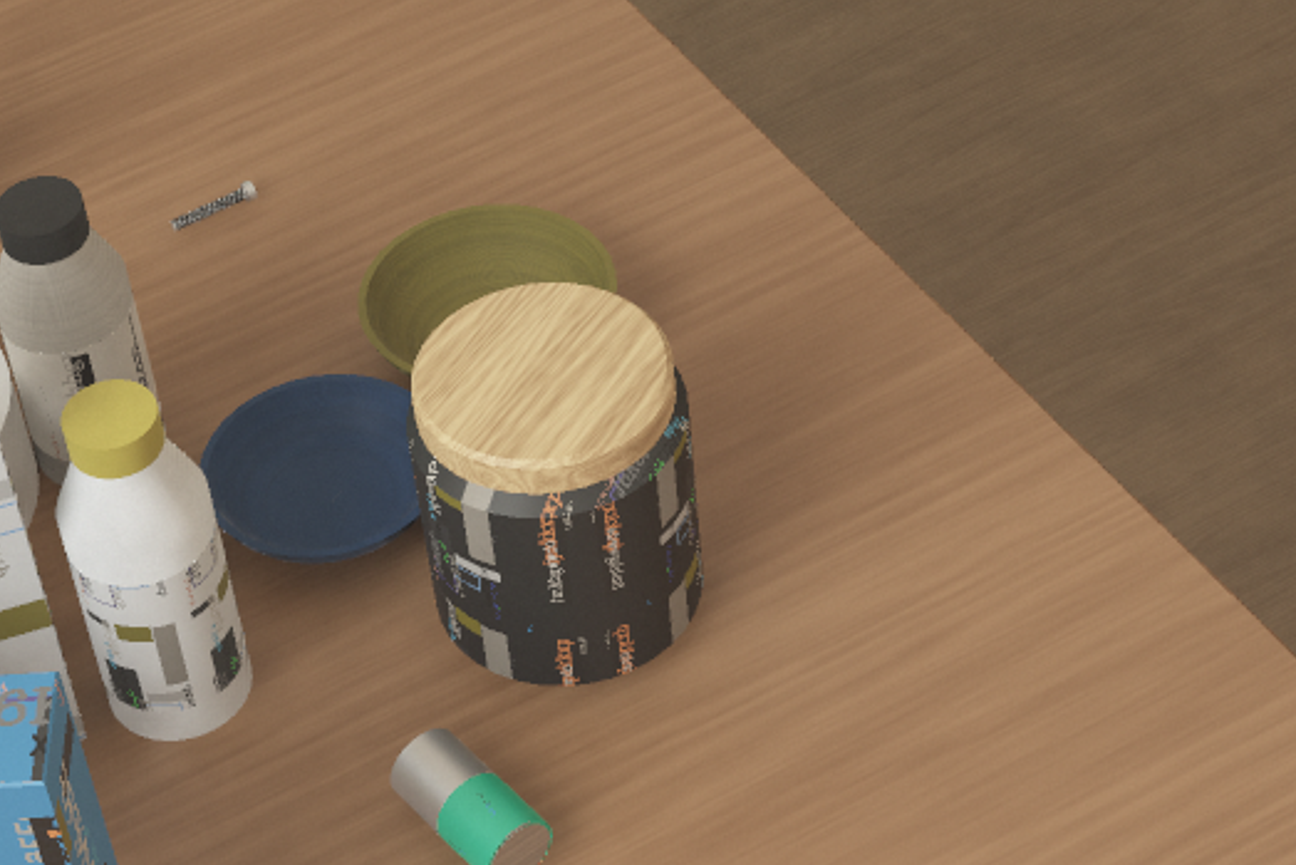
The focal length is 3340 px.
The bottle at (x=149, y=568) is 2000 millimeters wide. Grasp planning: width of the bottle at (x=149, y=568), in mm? Roughly 46 millimeters. The 2000 millimeters figure must have the wrong number or unit.
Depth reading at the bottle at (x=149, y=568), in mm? 1036 millimeters.
